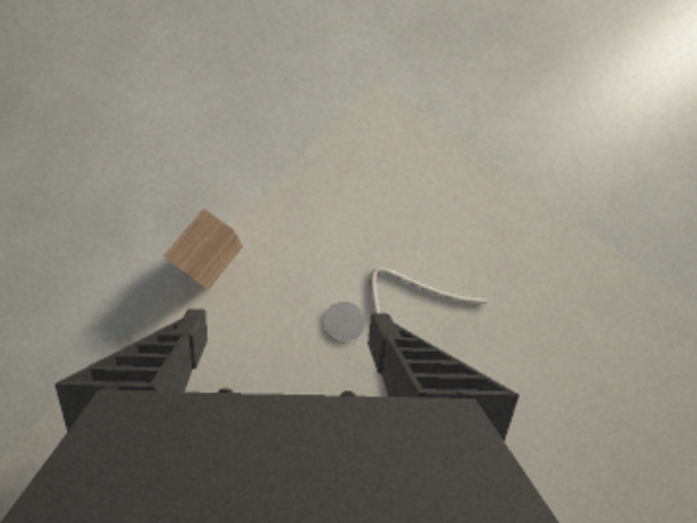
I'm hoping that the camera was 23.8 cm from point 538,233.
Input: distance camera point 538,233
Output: about 25.7 cm
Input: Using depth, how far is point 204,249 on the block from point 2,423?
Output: about 16.1 cm
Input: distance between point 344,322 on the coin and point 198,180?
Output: about 13.6 cm
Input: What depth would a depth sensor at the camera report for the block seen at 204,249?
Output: about 19.4 cm
